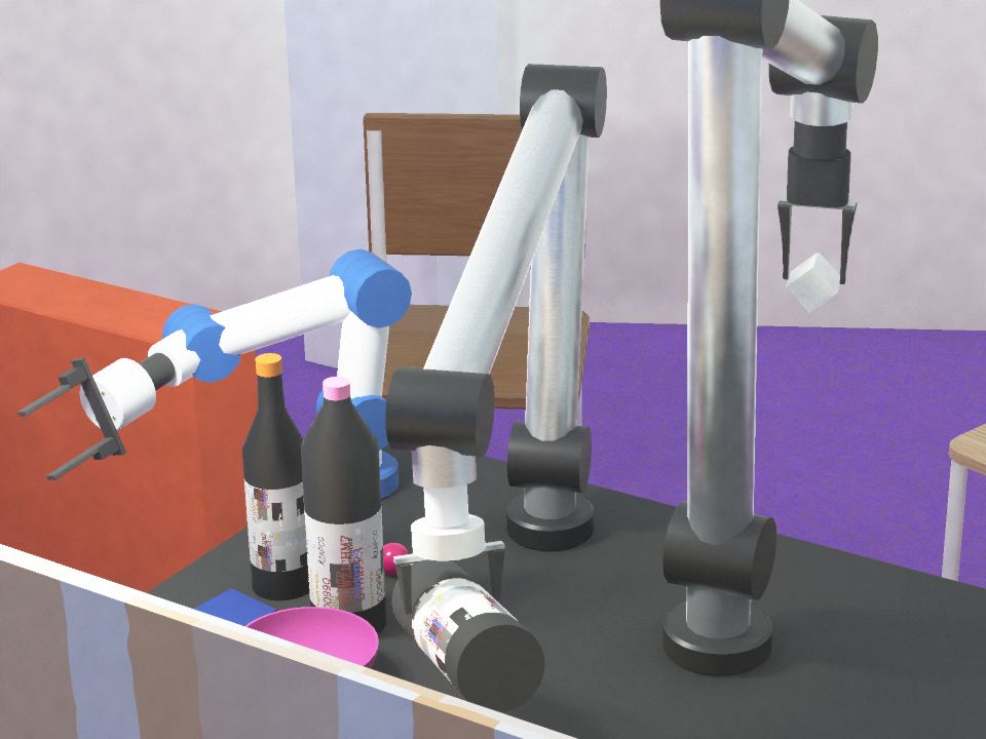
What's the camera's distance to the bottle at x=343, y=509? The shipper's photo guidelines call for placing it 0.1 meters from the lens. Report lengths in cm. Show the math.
Physical size ≈ 8.6 cm
Opposite edges: (304, 507), (380, 504)
Size in pixels = √((380 − 304)² + (507 − 504)²) = 76 px
Focal length ≈ 2040 px
Depth = focal length × physical size / size in pixels = 2040 × 8.6 / 76 = 230.8 cm
